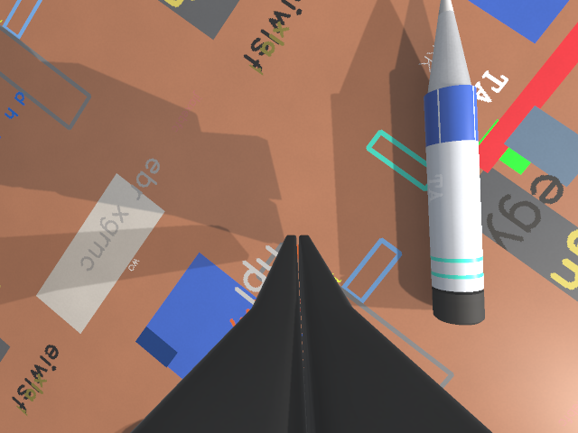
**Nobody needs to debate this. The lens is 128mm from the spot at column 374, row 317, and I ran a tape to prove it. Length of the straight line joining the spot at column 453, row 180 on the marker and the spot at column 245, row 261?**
around 81mm

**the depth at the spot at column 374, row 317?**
128mm

